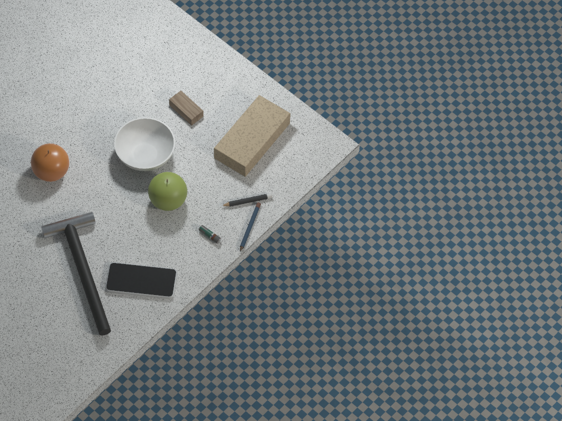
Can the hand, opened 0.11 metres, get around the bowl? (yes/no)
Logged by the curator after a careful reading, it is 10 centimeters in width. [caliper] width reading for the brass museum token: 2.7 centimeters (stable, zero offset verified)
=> yes
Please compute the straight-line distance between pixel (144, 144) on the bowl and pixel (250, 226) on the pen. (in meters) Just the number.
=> 0.24
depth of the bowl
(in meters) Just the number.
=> 3.13
